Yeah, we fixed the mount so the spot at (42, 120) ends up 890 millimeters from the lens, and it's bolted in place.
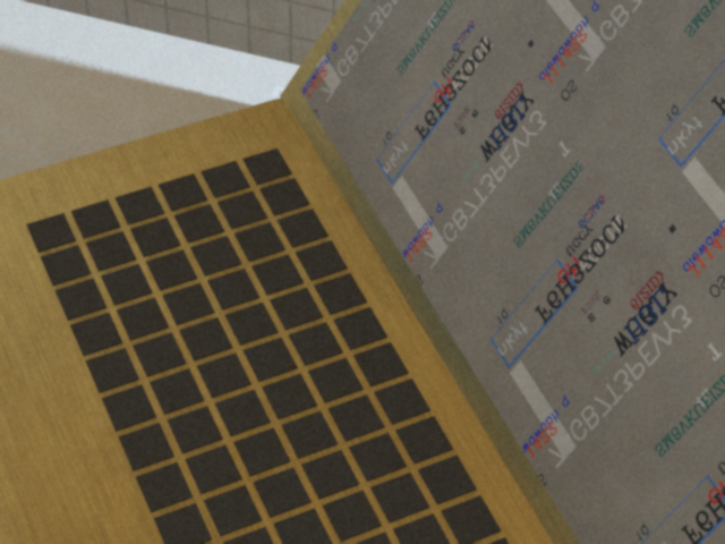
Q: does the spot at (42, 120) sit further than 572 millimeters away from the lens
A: Yes
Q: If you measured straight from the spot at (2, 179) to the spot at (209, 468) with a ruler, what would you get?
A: 210 millimeters
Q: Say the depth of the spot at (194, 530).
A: 709 millimeters
